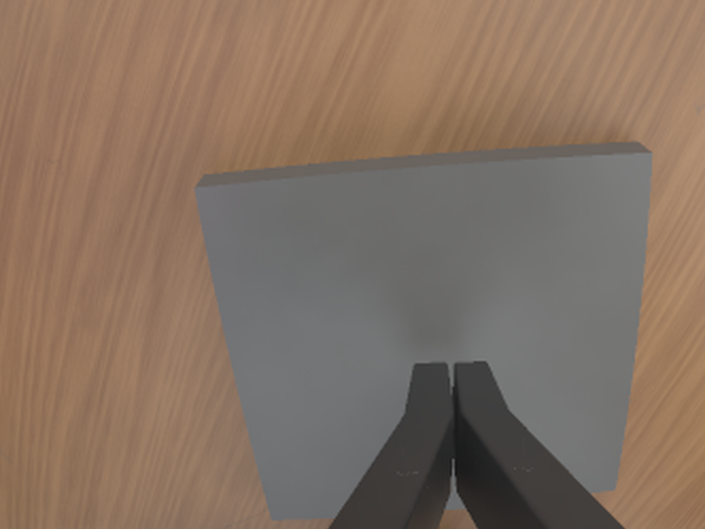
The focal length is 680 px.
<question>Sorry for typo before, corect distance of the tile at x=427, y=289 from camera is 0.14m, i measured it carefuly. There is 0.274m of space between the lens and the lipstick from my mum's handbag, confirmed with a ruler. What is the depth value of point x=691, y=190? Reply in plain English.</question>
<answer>Point x=691, y=190 has a depth from the camera of 0.137m.</answer>
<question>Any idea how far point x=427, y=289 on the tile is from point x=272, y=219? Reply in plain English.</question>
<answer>Point x=427, y=289 on the tile and point x=272, y=219 are 0.035m apart.</answer>
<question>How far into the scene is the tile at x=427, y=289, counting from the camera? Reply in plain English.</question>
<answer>Relative to the camera, the tile at x=427, y=289 sits at a depth of 0.14m.</answer>
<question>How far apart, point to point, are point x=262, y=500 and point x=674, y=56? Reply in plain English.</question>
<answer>As the crow flies, point x=262, y=500 to point x=674, y=56 is 0.153m.</answer>
